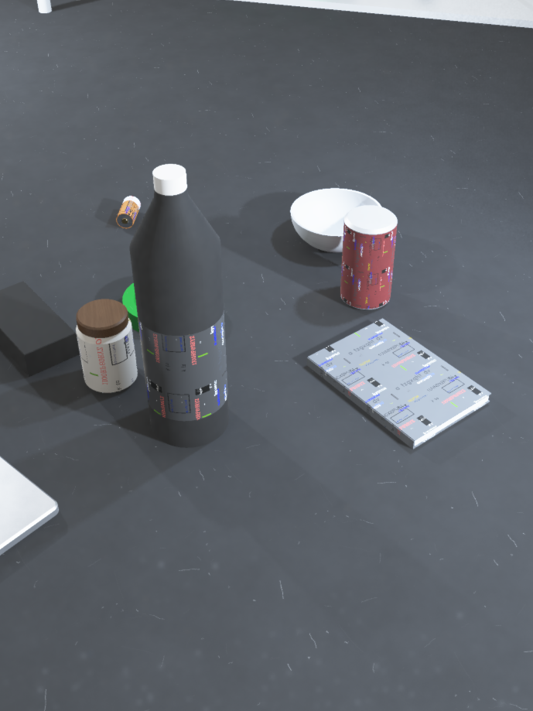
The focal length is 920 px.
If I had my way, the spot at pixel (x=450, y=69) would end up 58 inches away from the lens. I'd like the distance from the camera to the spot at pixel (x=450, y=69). Roughly 71 inches.
